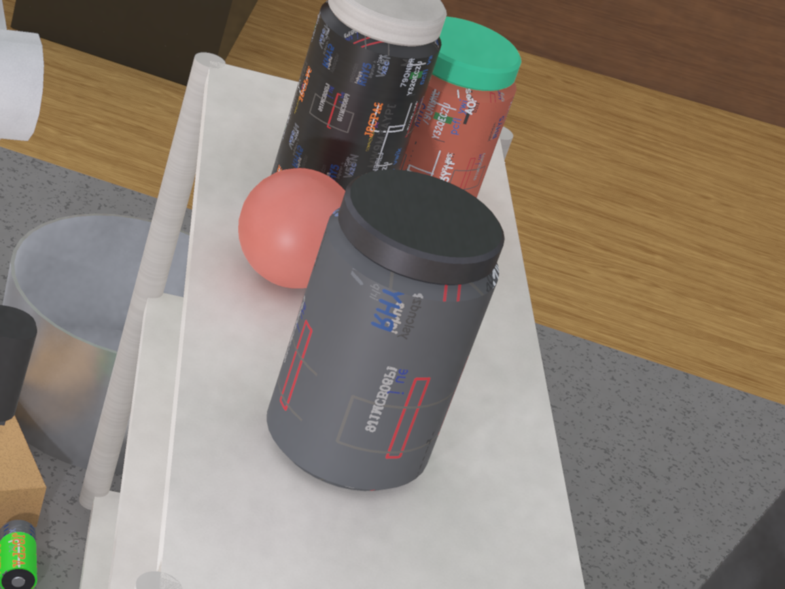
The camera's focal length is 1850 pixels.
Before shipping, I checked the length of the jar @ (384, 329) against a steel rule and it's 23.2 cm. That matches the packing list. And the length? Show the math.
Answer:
Actual size = 23.2 cm (your figure)
Answer: 23.2 cm
